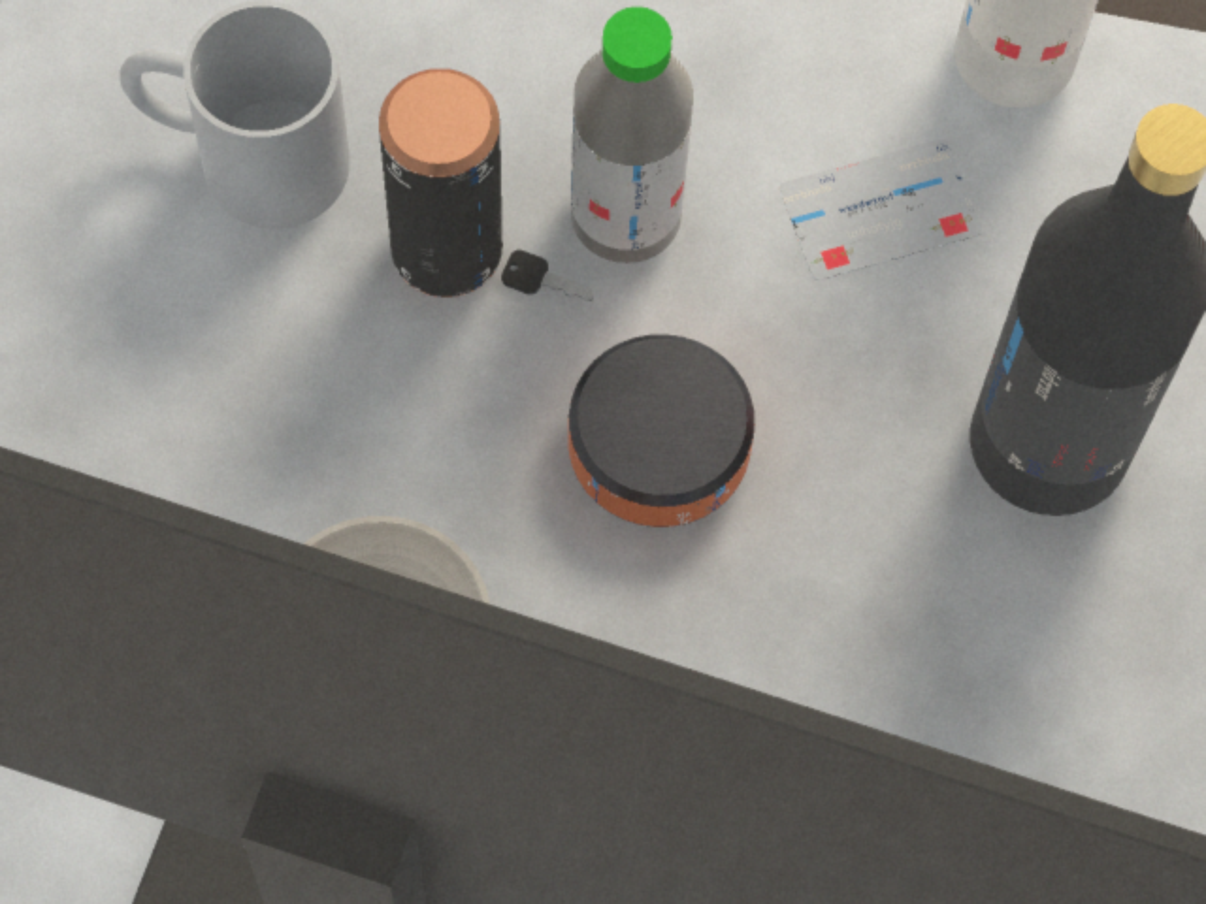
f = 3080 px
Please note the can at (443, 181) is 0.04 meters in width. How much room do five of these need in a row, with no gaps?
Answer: 0.2 meters
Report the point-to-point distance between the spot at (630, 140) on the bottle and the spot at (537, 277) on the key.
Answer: 0.1 meters
